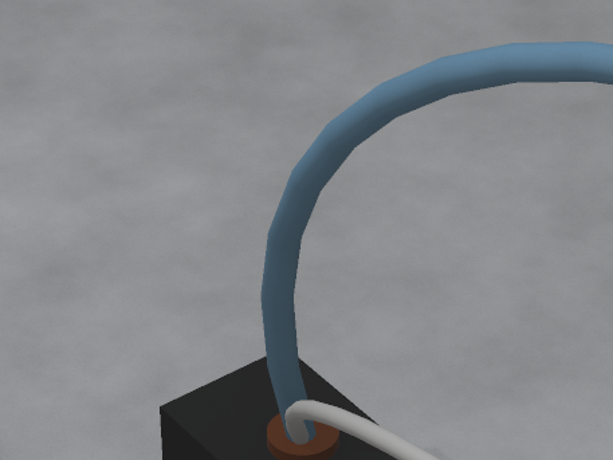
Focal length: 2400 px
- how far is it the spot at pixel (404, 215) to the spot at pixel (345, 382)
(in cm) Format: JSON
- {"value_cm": 12.4}
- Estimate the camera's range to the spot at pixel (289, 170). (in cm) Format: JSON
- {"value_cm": 114}
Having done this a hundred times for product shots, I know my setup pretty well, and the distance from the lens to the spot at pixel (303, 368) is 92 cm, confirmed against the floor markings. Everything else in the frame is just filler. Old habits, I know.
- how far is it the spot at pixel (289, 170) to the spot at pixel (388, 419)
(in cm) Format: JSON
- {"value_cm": 18.6}
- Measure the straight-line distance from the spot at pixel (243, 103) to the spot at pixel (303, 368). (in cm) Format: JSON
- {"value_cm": 29.7}
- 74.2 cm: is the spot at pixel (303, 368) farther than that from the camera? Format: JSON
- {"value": true}
